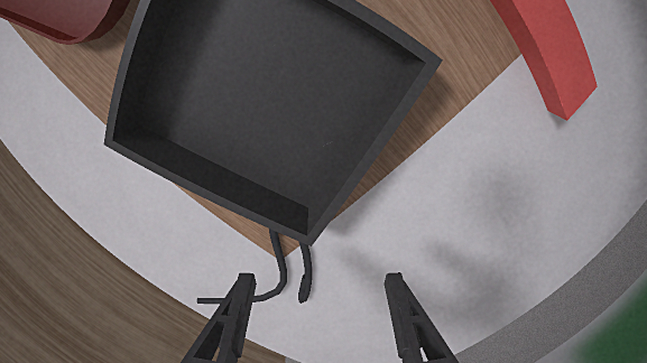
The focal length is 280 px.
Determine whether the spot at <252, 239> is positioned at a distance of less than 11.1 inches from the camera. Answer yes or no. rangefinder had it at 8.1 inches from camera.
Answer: yes
